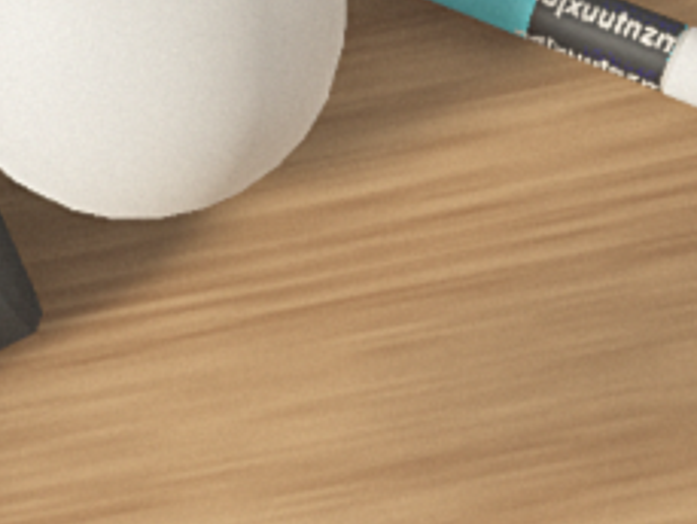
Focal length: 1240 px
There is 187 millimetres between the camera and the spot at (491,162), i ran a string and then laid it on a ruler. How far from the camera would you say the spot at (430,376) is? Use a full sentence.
In camera coordinates, the spot at (430,376) has a depth of 175 millimetres.
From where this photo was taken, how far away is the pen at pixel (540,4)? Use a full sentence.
Along the camera's viewing axis, the pen at pixel (540,4) is 185 millimetres out.
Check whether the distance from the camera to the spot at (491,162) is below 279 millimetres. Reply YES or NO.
YES
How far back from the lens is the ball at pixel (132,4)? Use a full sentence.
Relative to the camera, the ball at pixel (132,4) sits at a depth of 141 millimetres.
